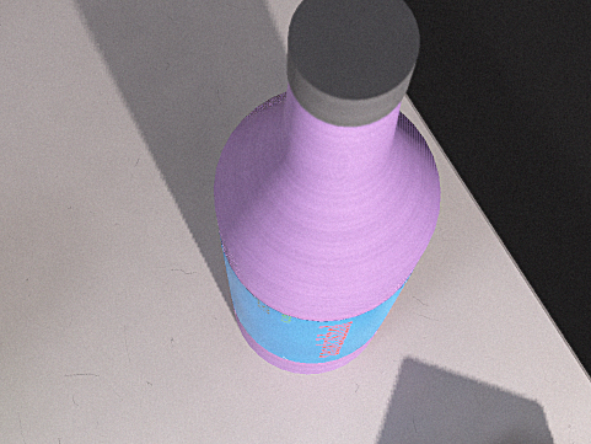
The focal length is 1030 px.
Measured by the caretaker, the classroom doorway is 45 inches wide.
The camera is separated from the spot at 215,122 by 21.6 inches.
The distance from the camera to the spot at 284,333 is 16.1 inches.
